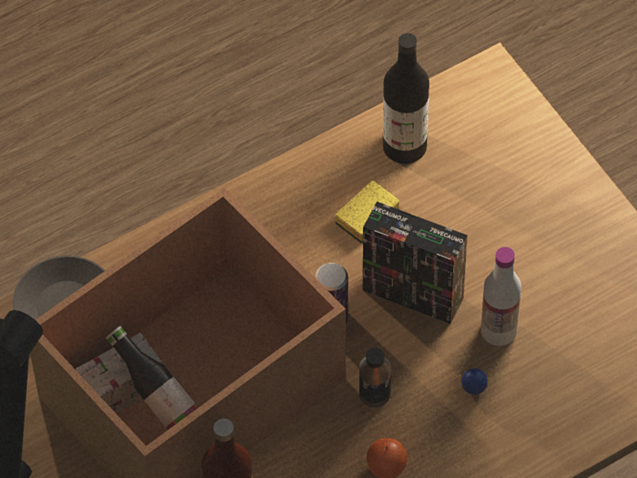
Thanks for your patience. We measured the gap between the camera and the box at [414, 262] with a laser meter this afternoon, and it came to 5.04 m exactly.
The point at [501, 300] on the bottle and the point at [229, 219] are 0.5 m apart.
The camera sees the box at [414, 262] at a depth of 5.04 m.
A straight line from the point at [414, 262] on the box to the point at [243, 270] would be 0.33 m long.
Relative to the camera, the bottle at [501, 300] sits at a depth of 5 m.
